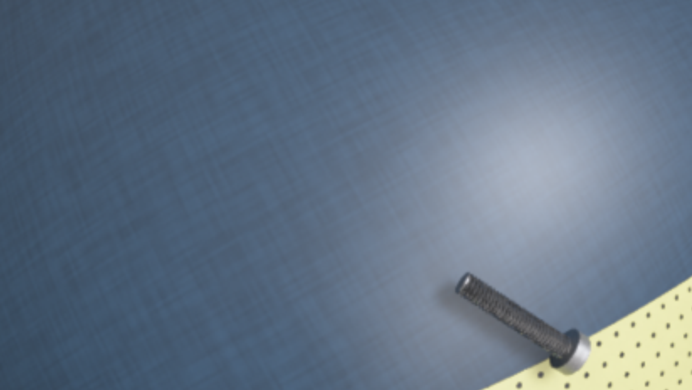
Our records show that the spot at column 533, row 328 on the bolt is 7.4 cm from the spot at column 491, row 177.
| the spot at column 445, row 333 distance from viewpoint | 19 cm |
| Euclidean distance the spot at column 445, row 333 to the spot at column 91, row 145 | 19.6 cm |
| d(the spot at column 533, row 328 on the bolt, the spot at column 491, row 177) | 7.4 cm |
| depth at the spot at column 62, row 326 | 18.3 cm |
